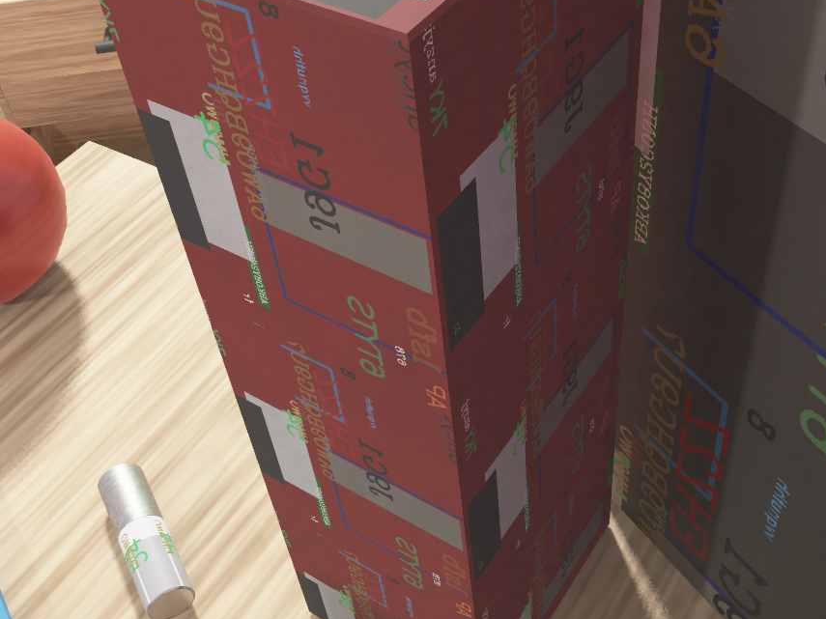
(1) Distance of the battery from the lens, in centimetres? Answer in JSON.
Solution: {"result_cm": 31.5}
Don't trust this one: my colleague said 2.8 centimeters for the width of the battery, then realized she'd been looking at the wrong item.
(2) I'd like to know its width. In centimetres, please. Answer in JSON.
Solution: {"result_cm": 1.4}
